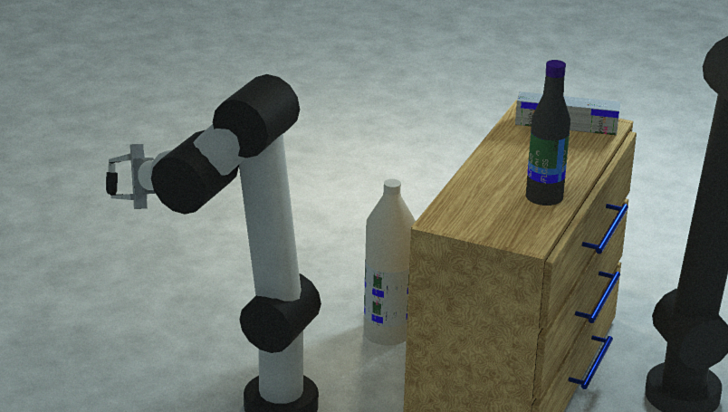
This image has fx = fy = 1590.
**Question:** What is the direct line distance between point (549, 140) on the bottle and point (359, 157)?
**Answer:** 1.1 meters

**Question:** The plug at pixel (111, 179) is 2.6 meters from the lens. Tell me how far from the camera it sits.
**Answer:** 2.6 meters

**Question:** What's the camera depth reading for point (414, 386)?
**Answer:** 2.5 meters

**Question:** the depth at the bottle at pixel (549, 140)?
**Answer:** 2.4 meters

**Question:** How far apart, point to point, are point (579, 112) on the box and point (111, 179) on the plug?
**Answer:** 0.8 meters

